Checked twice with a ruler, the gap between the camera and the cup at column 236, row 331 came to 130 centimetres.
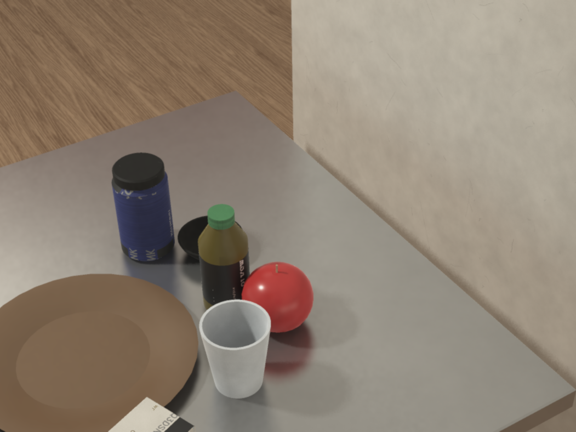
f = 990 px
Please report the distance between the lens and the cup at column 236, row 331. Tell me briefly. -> 130 centimetres.
